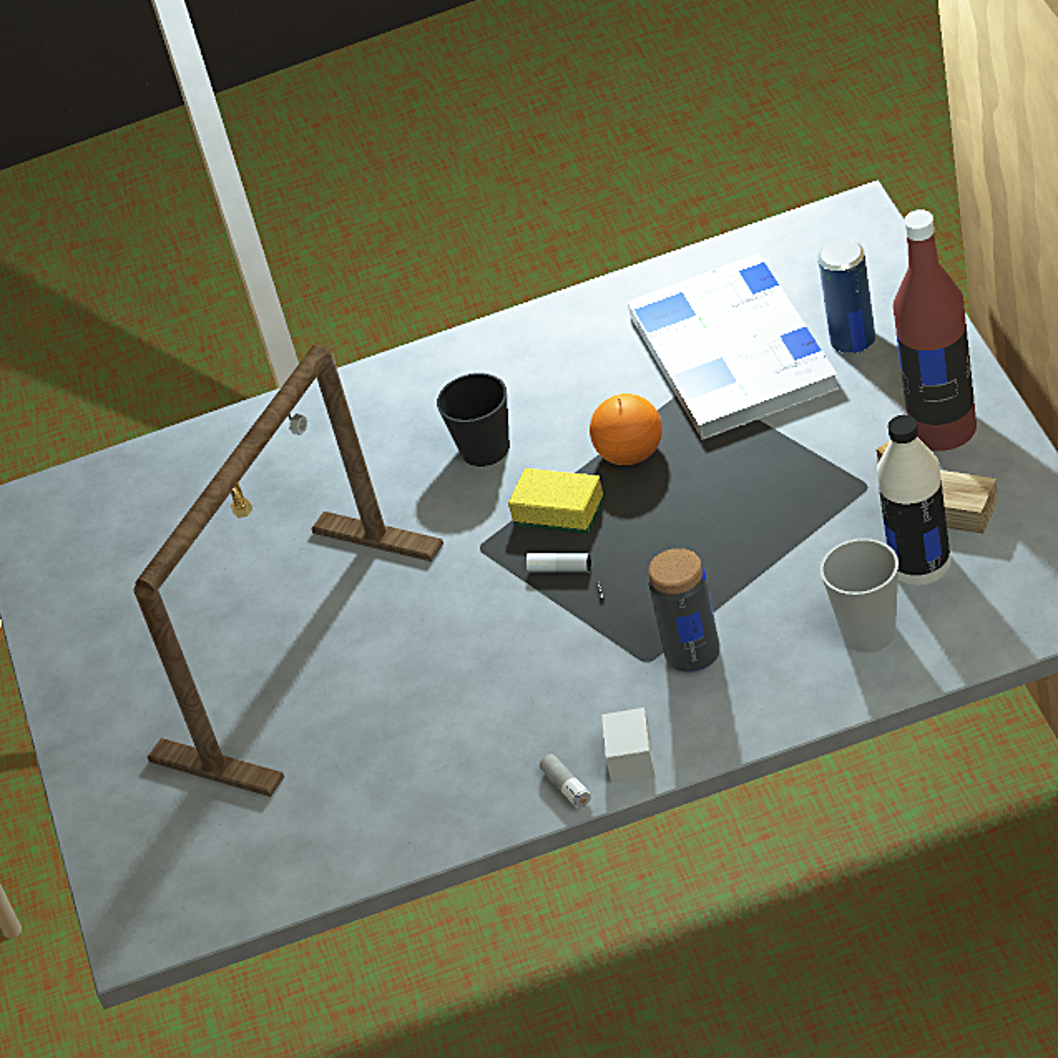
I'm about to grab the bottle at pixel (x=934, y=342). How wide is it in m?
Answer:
0.07
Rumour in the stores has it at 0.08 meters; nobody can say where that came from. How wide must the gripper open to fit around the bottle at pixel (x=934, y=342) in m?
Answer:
0.07
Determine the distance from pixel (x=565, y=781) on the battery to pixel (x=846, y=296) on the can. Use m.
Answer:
0.71
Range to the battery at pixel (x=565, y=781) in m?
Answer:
3.22
